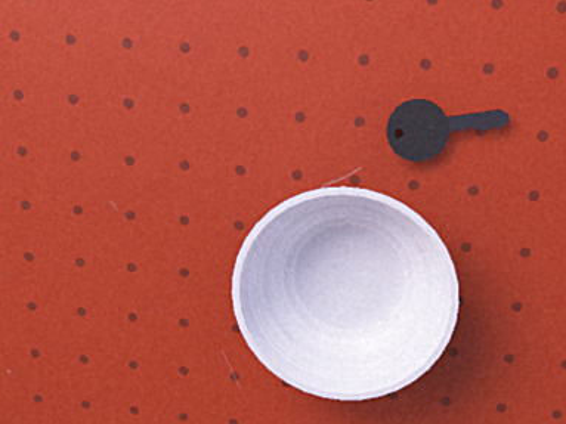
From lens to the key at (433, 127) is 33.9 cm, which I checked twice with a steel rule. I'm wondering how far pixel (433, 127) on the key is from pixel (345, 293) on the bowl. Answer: 9.2 cm
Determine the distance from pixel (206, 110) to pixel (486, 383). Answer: Straight line: 19.6 cm.
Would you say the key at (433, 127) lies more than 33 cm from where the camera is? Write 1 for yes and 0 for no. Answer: 1
